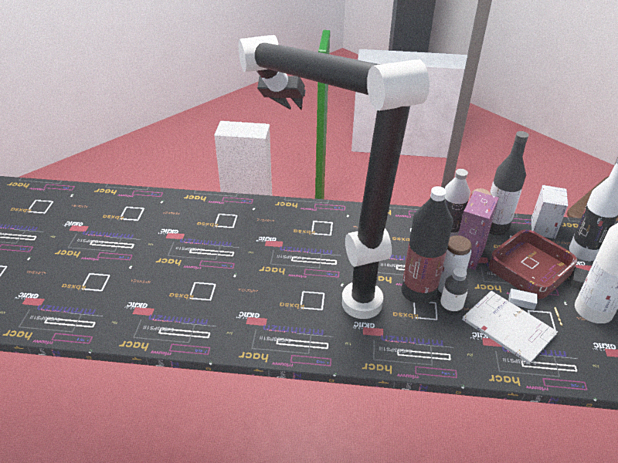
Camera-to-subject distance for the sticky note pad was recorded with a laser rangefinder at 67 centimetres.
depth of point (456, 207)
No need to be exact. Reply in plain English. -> About 153 centimetres from the camera.
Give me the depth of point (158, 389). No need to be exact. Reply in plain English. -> Close to 231 centimetres.
